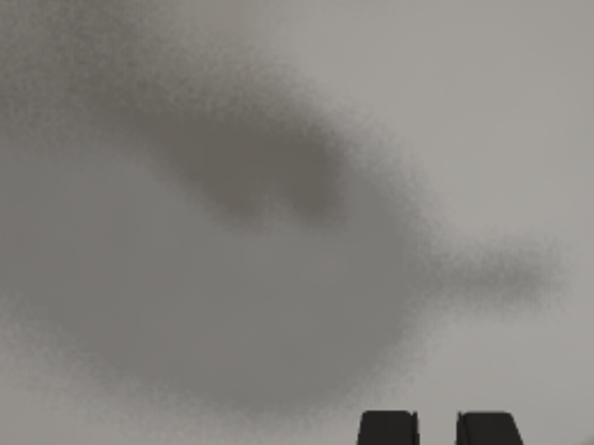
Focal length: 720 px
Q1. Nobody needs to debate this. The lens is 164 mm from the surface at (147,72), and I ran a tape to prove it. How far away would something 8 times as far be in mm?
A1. 1312

